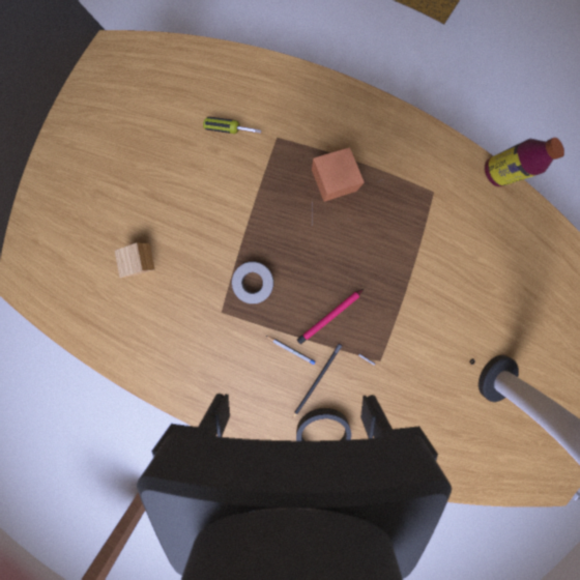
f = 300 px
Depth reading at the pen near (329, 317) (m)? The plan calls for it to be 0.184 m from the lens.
0.433
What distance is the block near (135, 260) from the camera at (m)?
0.401
